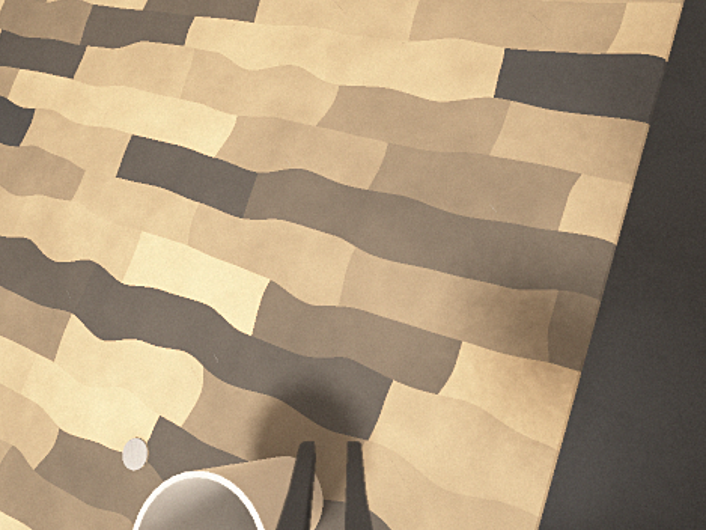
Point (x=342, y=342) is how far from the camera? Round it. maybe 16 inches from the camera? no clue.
Roughly 13 inches.
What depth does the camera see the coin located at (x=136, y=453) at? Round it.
About 14 inches from the camera.
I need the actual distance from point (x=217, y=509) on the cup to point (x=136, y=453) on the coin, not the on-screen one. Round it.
They're about 4 inches apart.
